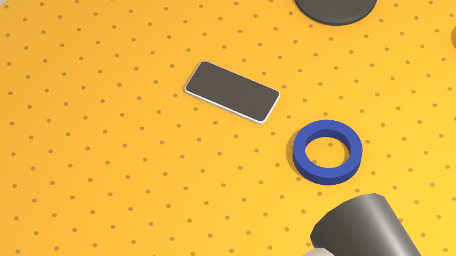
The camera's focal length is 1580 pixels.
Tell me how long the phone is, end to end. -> About 15 cm.
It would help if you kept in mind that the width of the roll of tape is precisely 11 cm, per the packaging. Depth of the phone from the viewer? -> About 258 cm.
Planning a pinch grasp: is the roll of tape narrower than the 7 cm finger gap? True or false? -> False.
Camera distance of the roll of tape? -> About 248 cm.
